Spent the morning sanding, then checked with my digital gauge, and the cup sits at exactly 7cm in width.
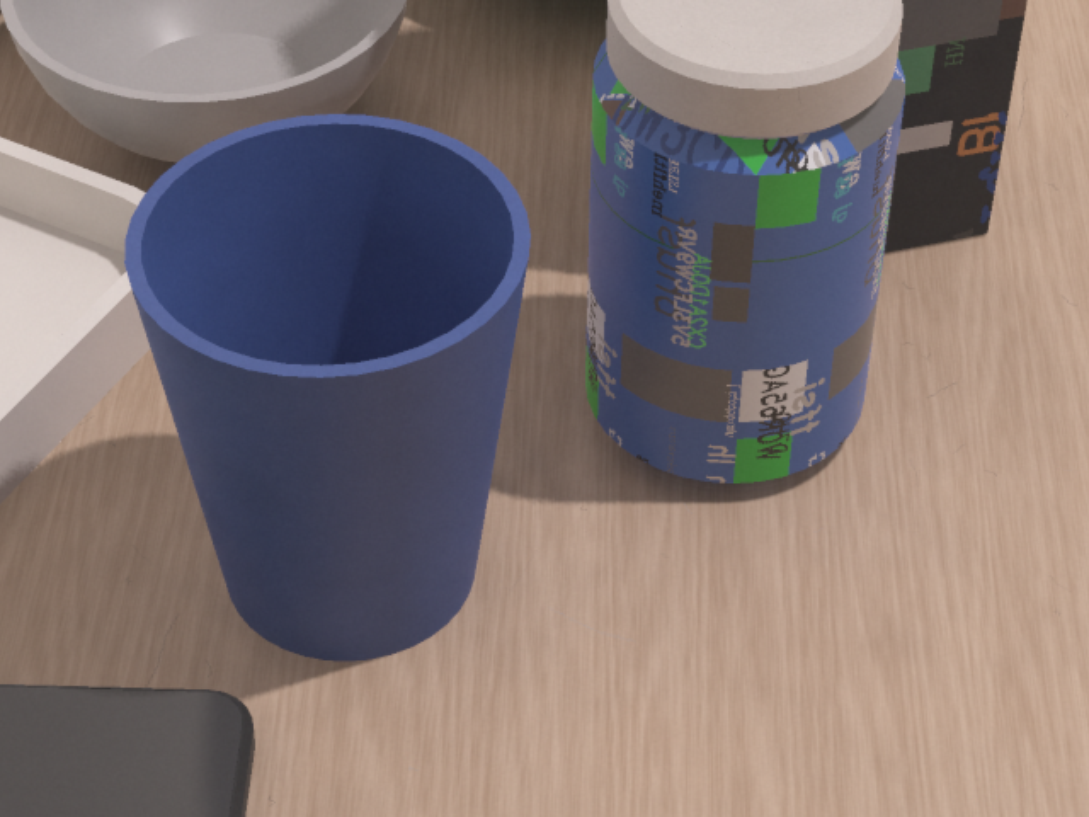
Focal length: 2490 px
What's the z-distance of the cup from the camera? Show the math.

Physical size ≈ 7.0 cm (from the question)
Edge pixels: (180, 435), (515, 328)
Apparent size = √((515 − 180)² + (435 − 328)²) = 352 px
Depth = focal length × physical size / apparent size = 2490 × 7.0 / 352 = 49.5 cm
